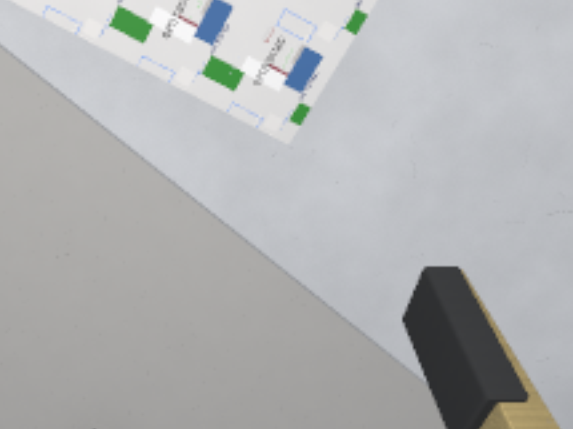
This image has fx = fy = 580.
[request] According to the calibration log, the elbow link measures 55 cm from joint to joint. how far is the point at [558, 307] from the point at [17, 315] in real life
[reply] 122.7 cm
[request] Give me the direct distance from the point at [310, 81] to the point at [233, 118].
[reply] 4.5 cm
